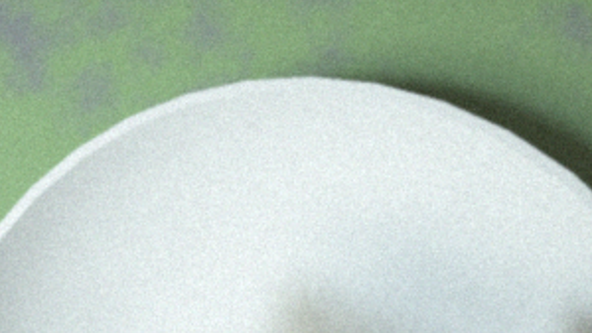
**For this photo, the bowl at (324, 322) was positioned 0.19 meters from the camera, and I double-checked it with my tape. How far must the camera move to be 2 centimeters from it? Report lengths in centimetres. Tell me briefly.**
That comes to 17 centimeters.

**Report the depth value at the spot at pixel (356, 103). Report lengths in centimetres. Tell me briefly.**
Depth: 16.7 centimeters.

